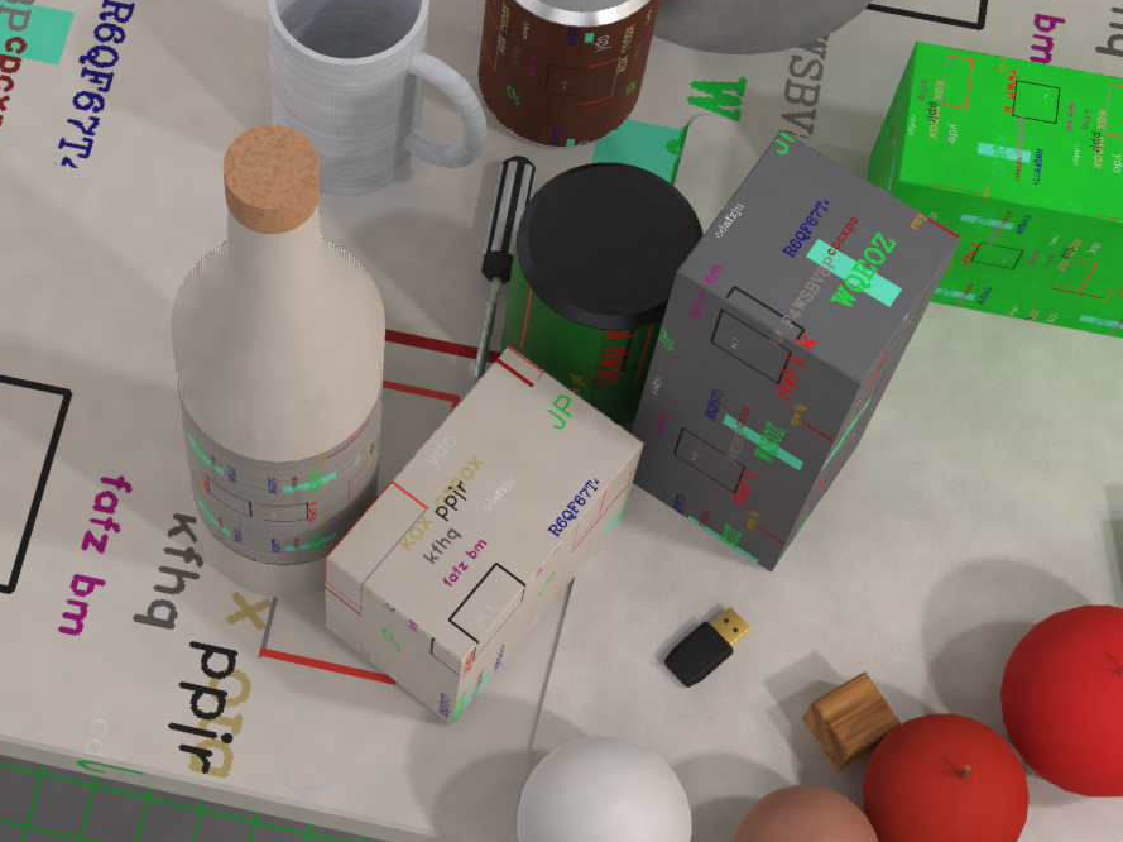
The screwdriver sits 108.8cm from the camera.
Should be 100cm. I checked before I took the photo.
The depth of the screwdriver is 100cm.
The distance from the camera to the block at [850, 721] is 90.4cm.
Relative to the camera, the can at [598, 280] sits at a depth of 89.3cm.
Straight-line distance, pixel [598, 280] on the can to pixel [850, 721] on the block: 18.5cm.
